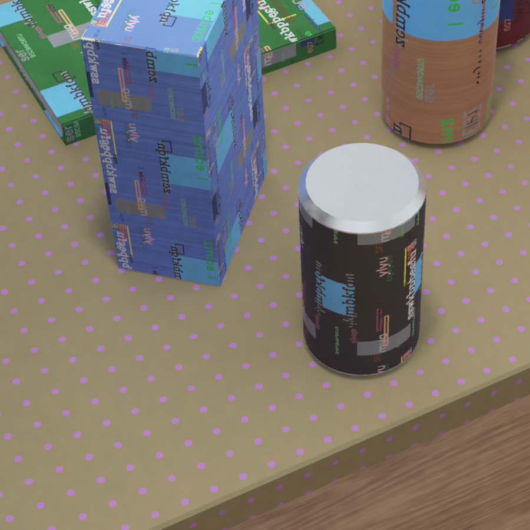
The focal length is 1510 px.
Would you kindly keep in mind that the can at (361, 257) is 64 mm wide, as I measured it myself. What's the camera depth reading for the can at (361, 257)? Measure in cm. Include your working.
Physical span = 6.4 cm (from the question)
Edges: (301, 259), (422, 259)
Span in pixels = 422 - 301 = 121 px
Distance from the camera = focal length * physical span / span in pixels = 1510 * 6.4 / 121 = 79.9 cm
